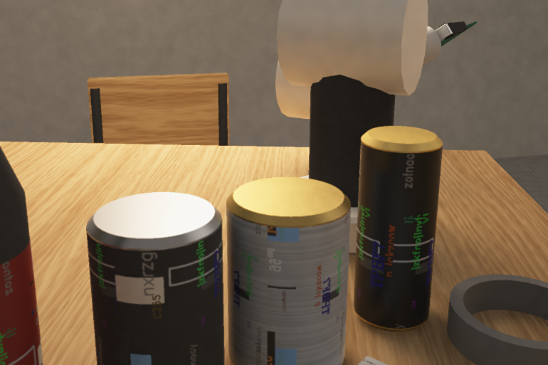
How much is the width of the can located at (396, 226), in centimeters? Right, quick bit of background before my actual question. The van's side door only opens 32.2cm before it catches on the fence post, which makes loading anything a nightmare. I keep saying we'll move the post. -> ~5.1cm.
